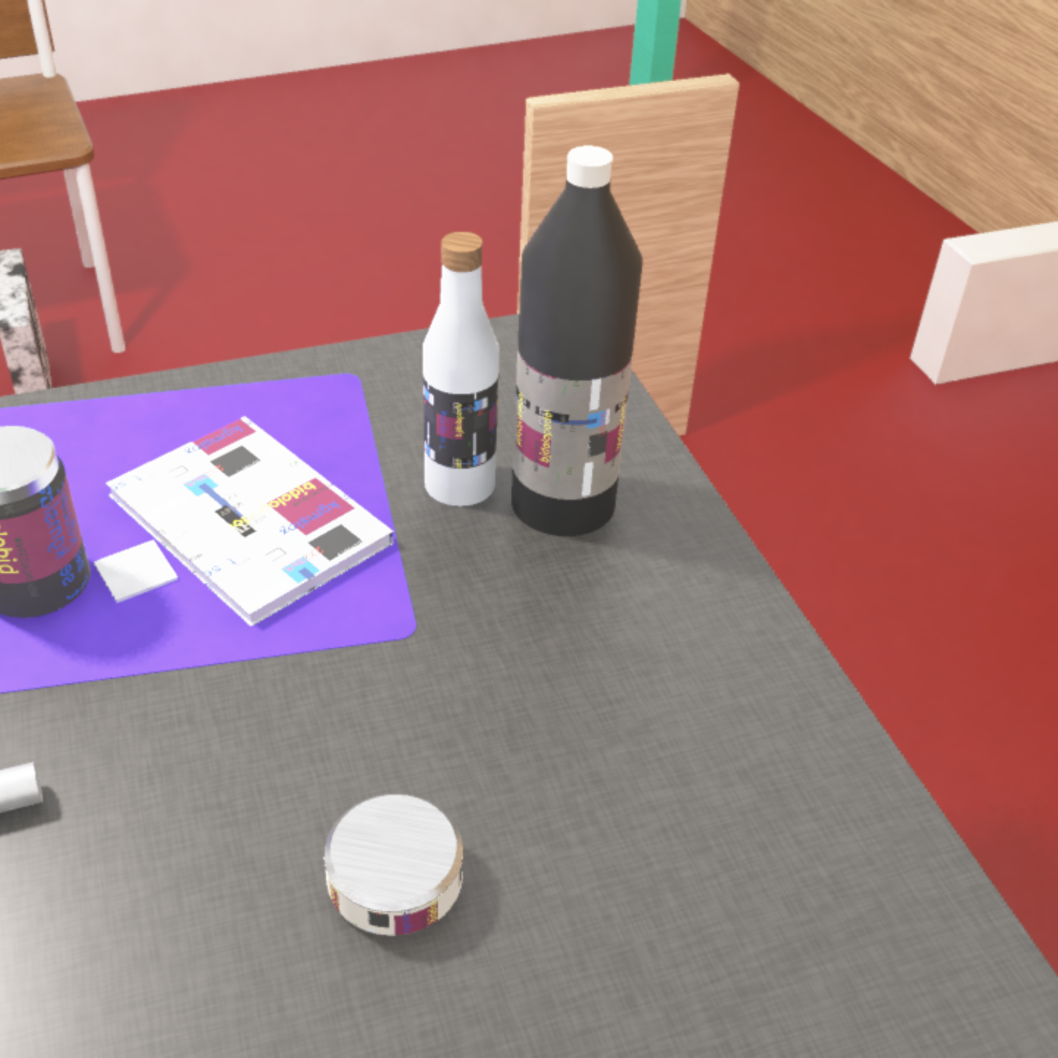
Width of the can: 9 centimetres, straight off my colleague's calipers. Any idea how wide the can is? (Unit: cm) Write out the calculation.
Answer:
Actual size = 9.0 cm (as stated)
So the width is 9.0 cm.
